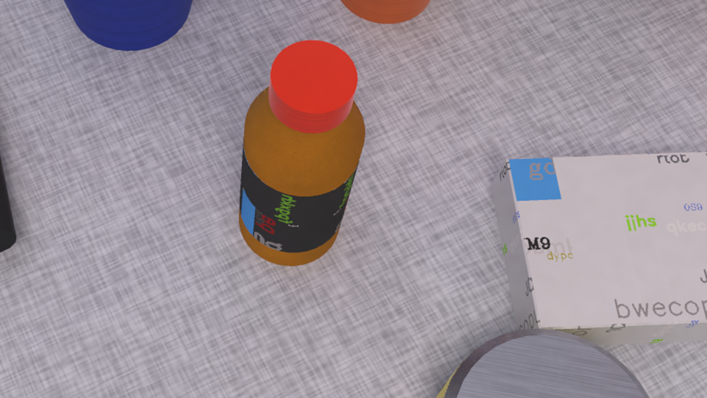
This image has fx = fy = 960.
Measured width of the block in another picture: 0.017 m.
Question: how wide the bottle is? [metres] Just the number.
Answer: 0.044

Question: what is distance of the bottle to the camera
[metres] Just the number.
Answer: 0.345

